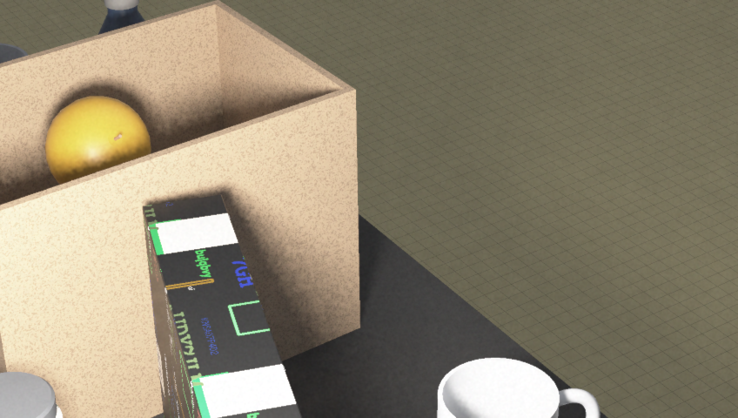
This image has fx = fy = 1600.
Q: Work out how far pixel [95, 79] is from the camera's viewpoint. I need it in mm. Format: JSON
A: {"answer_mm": 1288}
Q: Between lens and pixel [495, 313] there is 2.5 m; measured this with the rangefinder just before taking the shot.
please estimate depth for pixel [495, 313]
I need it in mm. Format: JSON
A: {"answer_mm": 2500}
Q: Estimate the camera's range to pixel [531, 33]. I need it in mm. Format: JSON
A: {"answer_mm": 3346}
